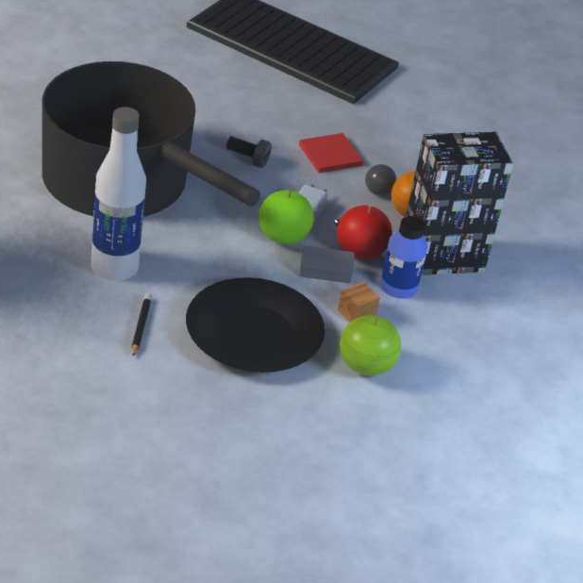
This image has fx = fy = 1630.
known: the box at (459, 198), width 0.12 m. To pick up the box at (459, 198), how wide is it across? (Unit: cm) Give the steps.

Real size = 12.0 cm (given)
Answer: 12.0 cm
